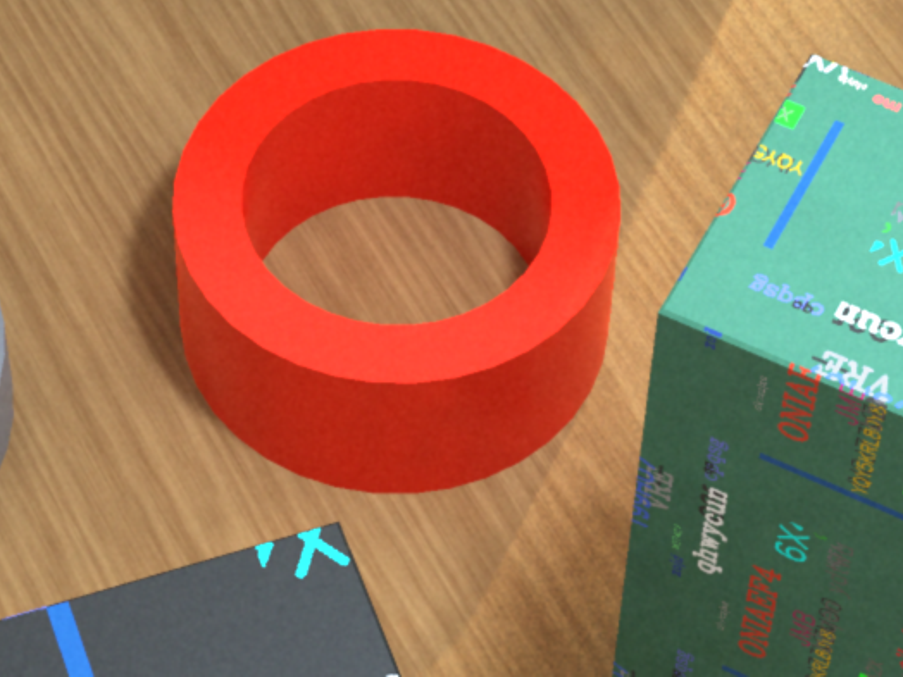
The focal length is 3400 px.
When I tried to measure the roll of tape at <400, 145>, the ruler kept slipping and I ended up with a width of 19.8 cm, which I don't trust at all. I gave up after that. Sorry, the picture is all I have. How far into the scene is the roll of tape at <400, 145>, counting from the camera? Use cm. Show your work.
Real span ≈ 10.6 cm
Endpoints: (176, 261), (616, 261)
Span in pixels = 616 - 176 = 440 px
Distance from the camera = focal length × real span / span in pixels = 3400 × 10.6 / 440 = 81.9 cm
